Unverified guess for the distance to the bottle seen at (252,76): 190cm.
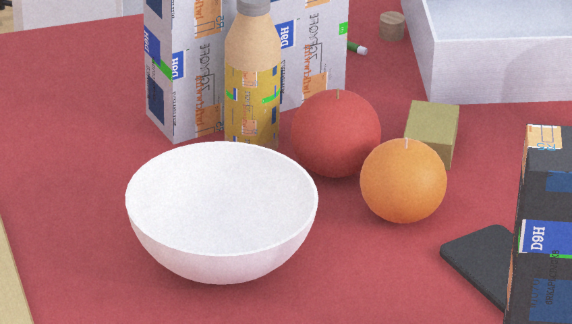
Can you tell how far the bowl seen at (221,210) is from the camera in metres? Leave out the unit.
1.61
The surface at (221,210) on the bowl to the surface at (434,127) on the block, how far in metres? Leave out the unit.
0.22
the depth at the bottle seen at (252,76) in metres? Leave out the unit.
1.64
